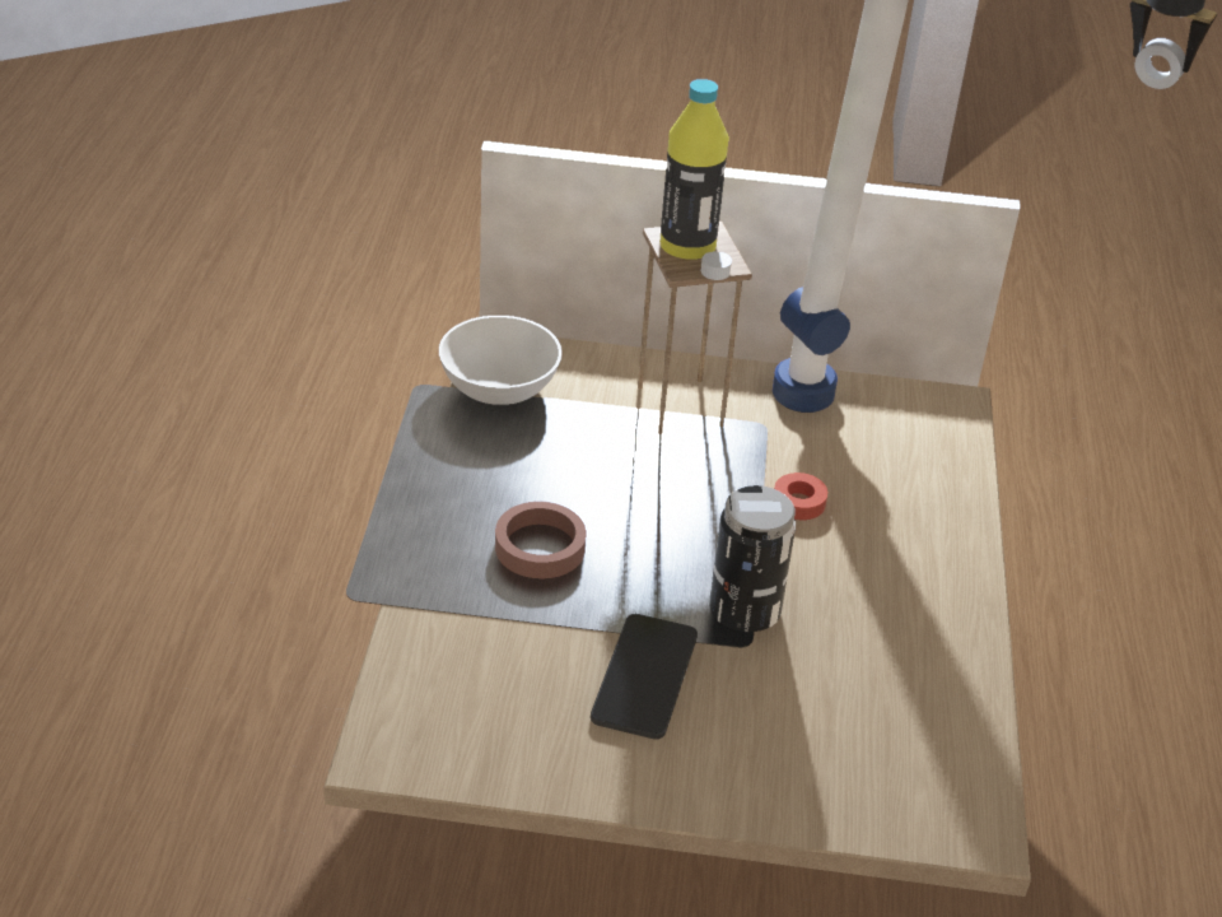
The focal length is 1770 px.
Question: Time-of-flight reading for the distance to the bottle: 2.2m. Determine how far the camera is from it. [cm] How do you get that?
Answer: Distance from the camera = 220.0 cm (your figure)
Answer: 220.0 cm
